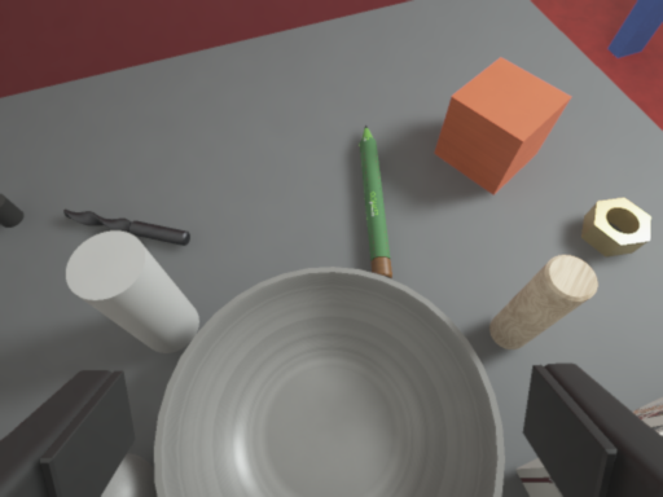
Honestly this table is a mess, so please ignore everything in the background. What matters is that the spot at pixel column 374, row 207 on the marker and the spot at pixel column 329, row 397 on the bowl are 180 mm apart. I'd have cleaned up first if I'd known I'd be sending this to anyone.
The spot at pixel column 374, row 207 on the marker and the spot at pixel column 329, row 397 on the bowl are 180 mm apart.
